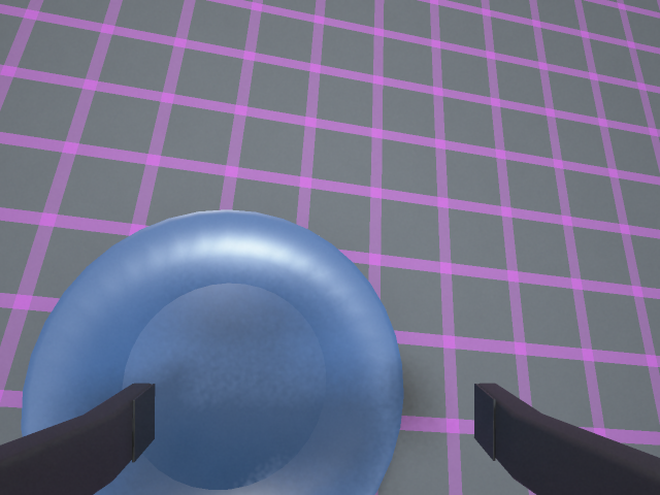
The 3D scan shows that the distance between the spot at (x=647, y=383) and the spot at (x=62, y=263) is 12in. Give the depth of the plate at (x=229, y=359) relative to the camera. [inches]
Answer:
8in.
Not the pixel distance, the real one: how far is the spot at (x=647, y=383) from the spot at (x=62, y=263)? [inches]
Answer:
I get 12in.
